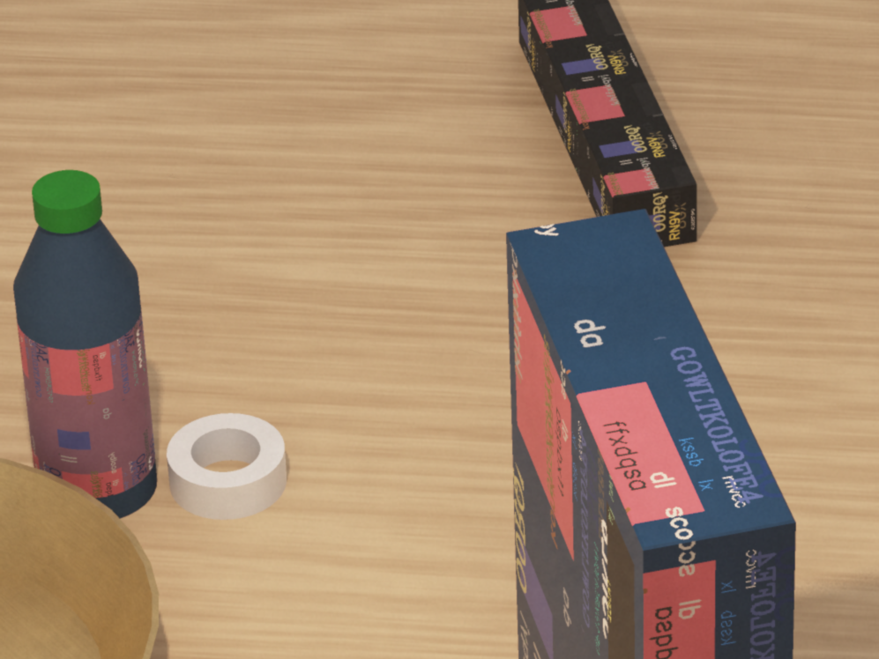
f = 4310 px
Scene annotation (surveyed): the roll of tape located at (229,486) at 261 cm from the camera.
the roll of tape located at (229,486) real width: 7 cm
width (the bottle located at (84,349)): 7 cm
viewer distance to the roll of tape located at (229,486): 261 cm
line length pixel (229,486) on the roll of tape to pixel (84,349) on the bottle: 13 cm
